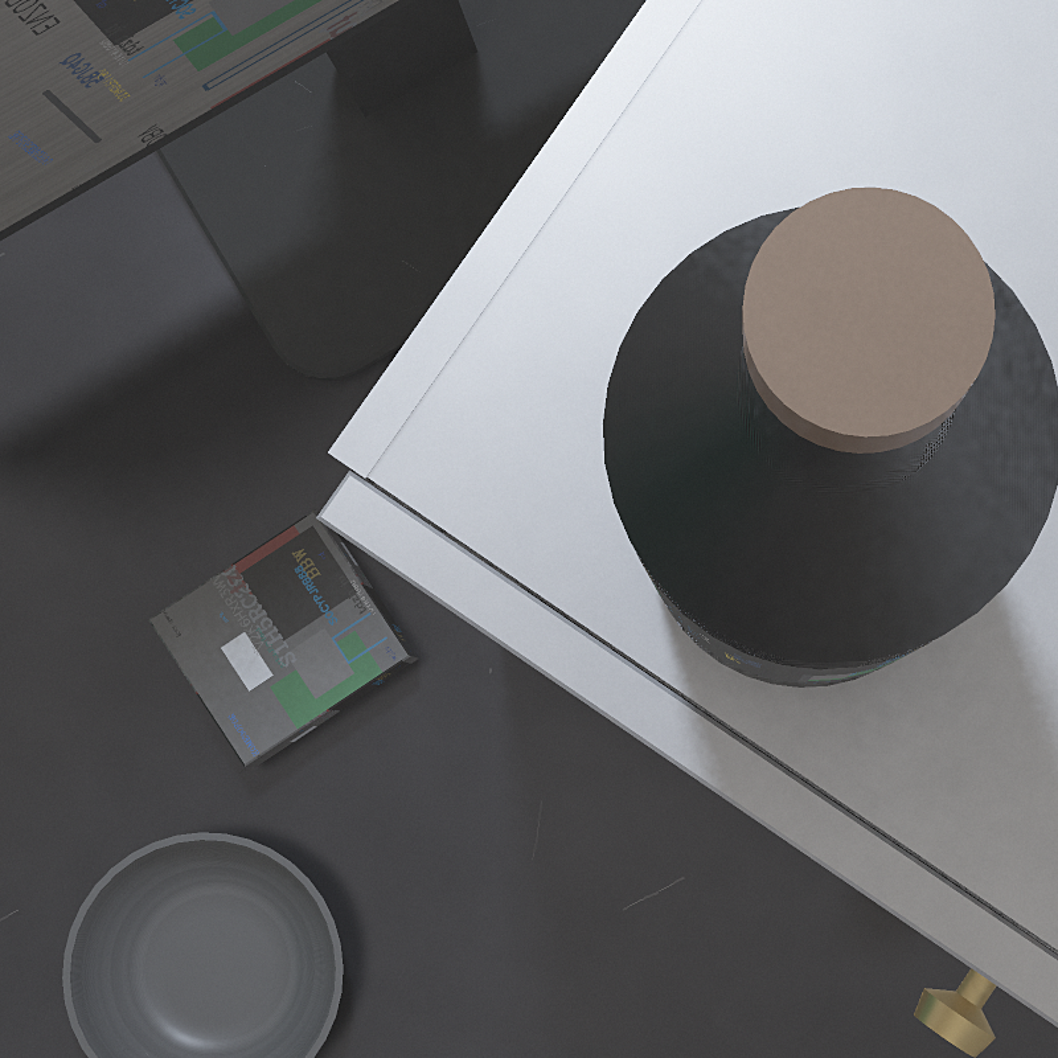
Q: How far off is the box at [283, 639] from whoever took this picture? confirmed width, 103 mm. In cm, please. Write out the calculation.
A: True size ≈ 10.3 cm (as stated)
Edges: (198, 695), (368, 583)
Size in the image = sqrt((368 - 198)^2 + (695 - 583)^2) = 204 px
Focal length ≈ 2490 px
Depth = focal length * true size / size in the image = 2490 * 10.3 / 204 = 125.7 cm
